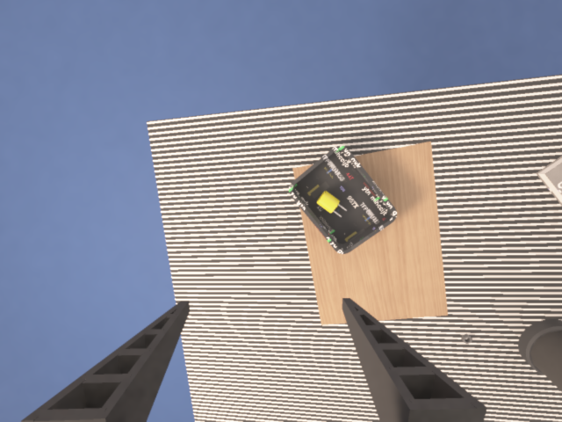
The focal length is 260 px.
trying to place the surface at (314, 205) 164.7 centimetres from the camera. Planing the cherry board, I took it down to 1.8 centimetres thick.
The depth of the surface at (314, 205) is 43.5 centimetres.
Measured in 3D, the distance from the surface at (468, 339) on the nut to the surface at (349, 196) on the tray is 31.3 centimetres.
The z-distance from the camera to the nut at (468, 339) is 43.9 centimetres.
